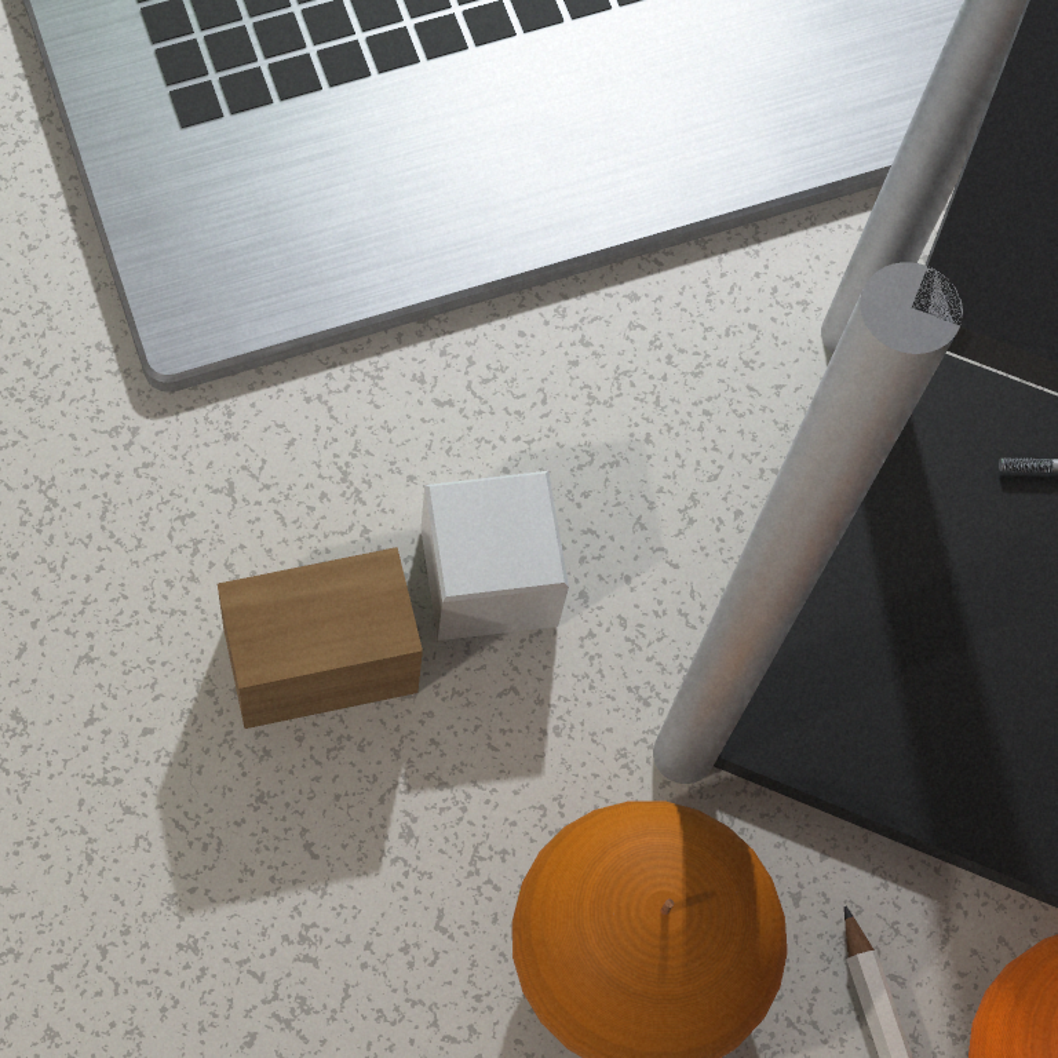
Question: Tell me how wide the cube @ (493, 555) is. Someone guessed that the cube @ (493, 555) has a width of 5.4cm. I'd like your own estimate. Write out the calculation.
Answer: Distance from the camera: about 74.6 cm
Edges: (426, 563), (562, 546)
Size in the image = sqrt((562 - 426)^2 + (563 - 546)^2) = 137 px
Focal length: about 2290 px
Physical size = distance from the camera * size in the image / focal length = 74.6 * 137 / 2290 = 4.5 cm
